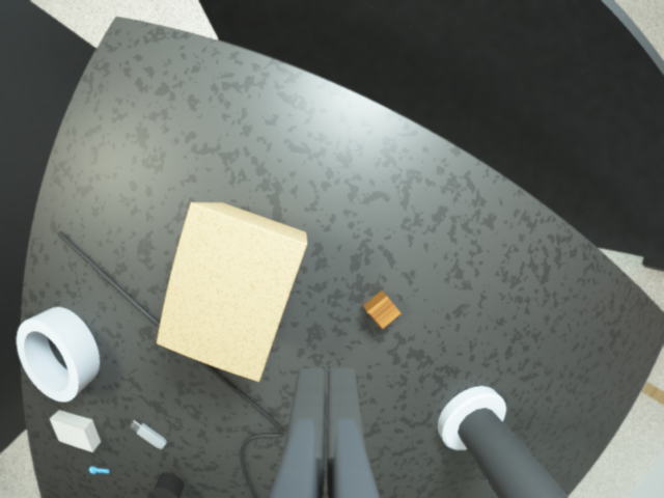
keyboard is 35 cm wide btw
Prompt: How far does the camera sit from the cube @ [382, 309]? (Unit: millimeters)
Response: Approximately 289 millimetres

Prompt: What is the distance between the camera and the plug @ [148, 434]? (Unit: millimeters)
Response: Approximately 304 millimetres

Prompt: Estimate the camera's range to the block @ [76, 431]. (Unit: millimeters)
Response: Approximately 279 millimetres

